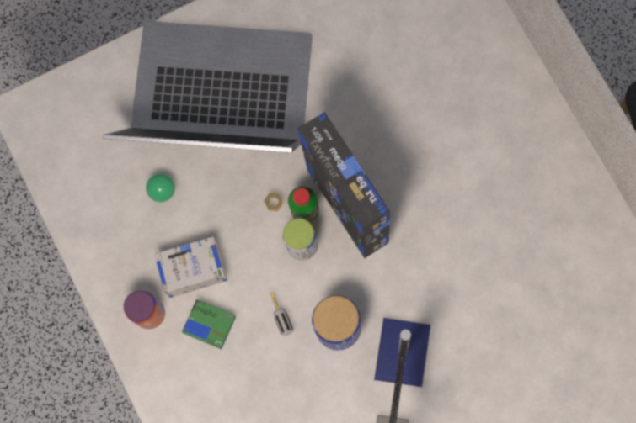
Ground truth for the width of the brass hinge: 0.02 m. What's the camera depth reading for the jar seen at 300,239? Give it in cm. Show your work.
True size ≈ 5.9 cm
Opposite edges: (285, 244), (315, 234)
Size in the image = √((315 − 285)² + (244 − 234)²) = 32 px
Focal length ≈ 1200 px
Depth = focal length × true size ÷ size in the image = 1200 × 5.9 ÷ 32 = 221.2 cm
